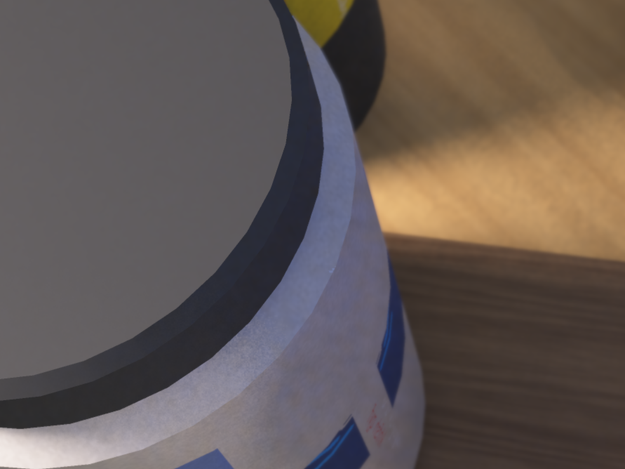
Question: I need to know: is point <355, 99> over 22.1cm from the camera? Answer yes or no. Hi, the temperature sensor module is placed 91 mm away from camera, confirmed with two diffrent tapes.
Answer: yes

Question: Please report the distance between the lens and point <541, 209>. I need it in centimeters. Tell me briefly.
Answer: 29.8cm, roughly.

